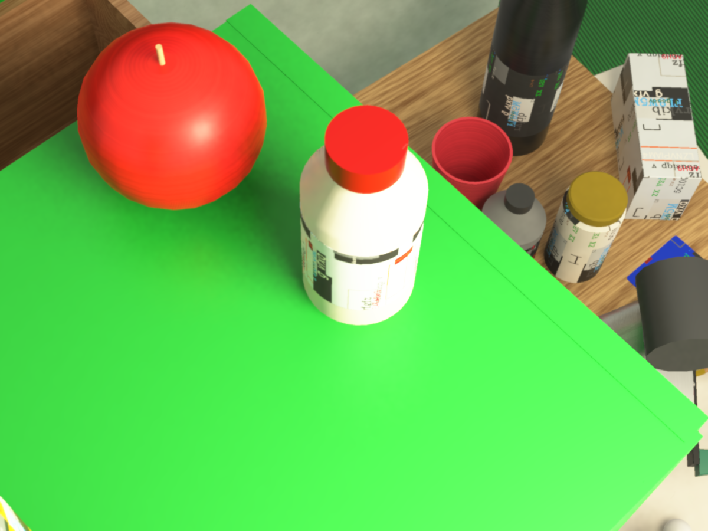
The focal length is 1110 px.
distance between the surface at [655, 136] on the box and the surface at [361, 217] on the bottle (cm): 89.8
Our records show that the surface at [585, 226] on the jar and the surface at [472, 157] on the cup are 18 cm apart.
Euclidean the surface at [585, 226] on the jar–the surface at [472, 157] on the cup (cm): 18
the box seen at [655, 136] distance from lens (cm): 123.9
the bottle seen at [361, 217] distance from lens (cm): 40.9
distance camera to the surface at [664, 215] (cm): 128.6
